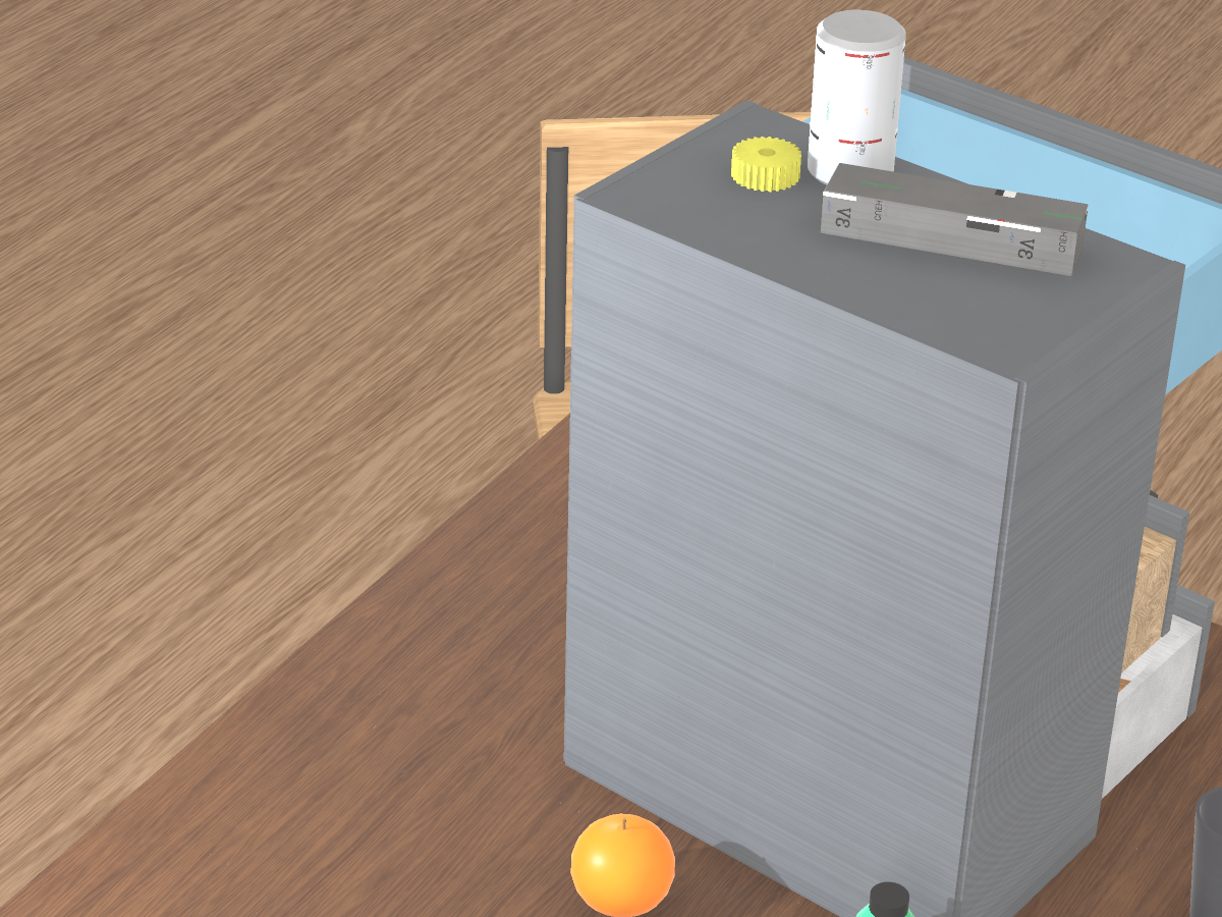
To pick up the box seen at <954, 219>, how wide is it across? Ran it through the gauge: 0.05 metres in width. 0.05 metres.
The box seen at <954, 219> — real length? 0.17 metres.
